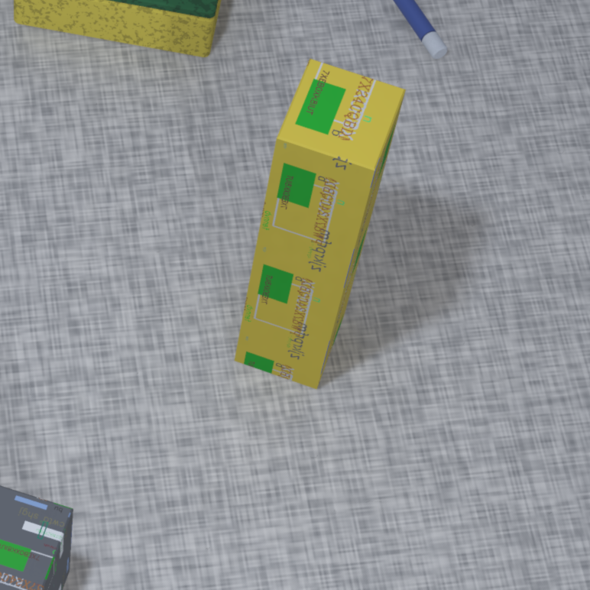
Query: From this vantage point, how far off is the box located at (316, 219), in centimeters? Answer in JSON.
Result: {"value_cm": 87.8}
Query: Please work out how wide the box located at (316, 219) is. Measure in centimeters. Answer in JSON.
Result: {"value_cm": 4.8}
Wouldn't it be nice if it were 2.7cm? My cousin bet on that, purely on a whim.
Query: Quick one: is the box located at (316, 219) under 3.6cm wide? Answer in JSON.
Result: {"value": false}
